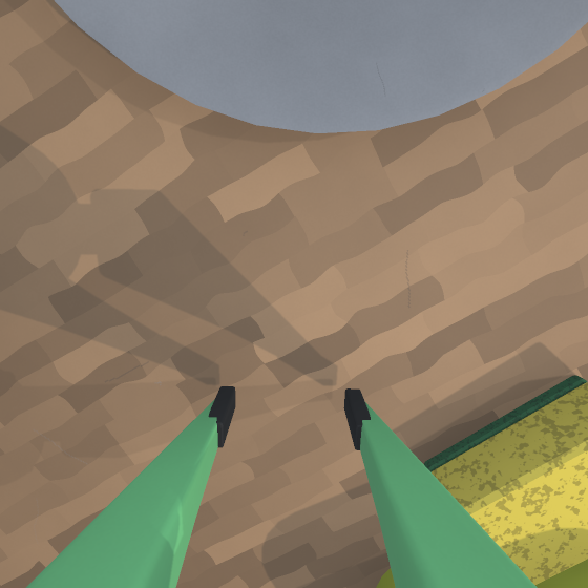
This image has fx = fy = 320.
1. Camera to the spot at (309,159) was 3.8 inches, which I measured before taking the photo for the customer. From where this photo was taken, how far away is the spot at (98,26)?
3 inches.
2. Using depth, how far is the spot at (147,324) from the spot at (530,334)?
5.3 inches.
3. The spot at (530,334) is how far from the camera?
4.4 inches.
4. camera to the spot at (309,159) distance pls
3.8 inches.
